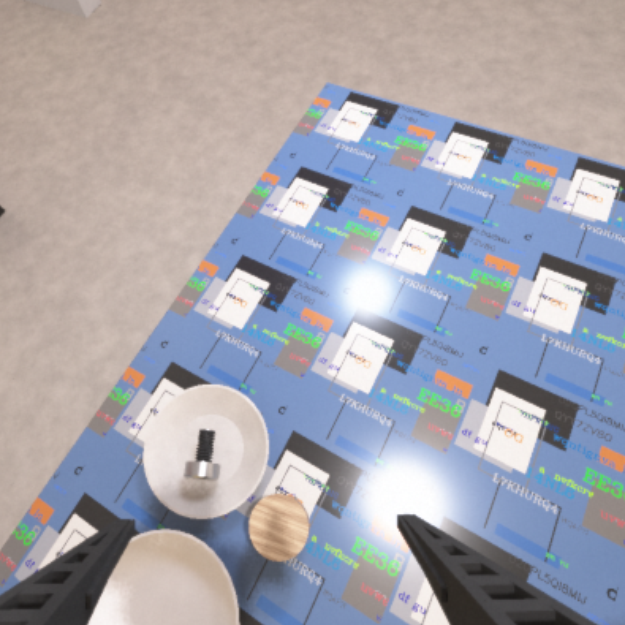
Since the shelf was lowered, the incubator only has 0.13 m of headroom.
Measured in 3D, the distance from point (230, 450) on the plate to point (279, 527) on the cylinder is 0.107 m.
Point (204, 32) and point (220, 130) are 0.674 m apart.
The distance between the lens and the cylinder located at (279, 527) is 0.408 m.
